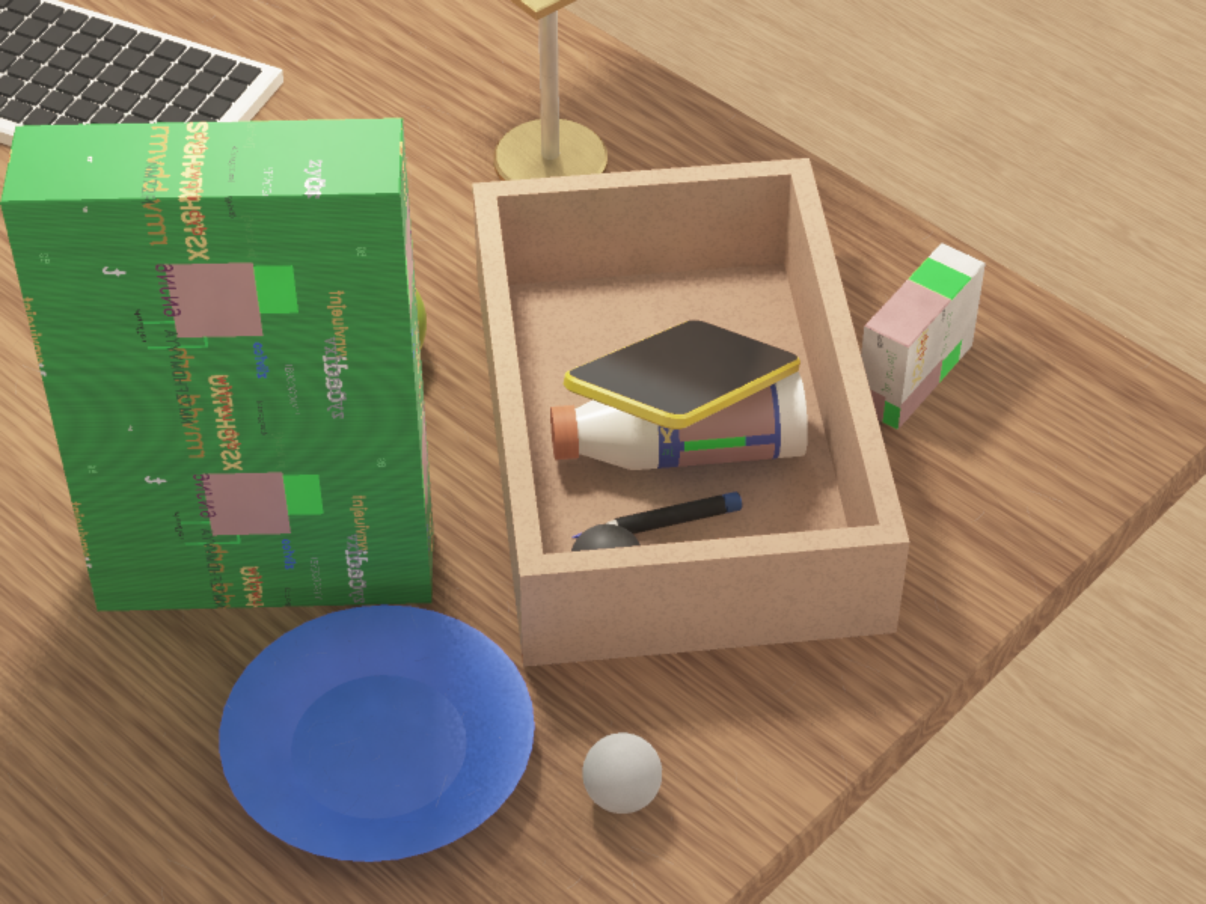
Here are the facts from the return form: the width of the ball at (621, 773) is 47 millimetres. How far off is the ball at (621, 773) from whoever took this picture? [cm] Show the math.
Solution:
Actual size = 4.7 cm, as given
Edges: (584, 773), (661, 773)
Size in the image = 661 - 584 = 77 px
Focal length: about 2460 px
Distance = focal length * actual size / size in the image = 2460 * 4.7 / 77 = 150.2 cm
